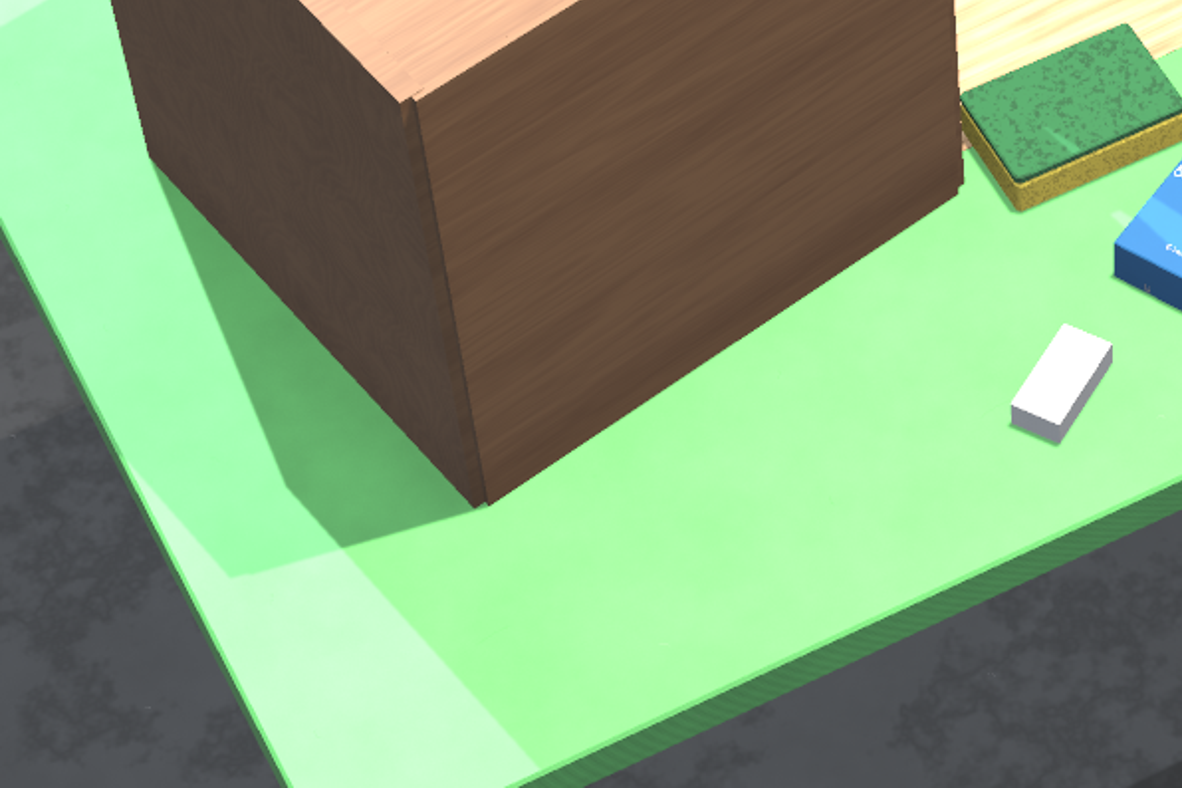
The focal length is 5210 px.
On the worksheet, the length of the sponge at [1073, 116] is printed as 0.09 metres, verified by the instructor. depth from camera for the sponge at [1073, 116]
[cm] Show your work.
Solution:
Physical size = 9.0 cm (as stated)
Opposite edges: (981, 156), (1164, 76)
Size in the image = √((1164 - 981)² + (156 - 76)²) = 200 px
Depth = focal length × physical size / size in the image = 5210 × 9.0 / 200 = 234.4 cm
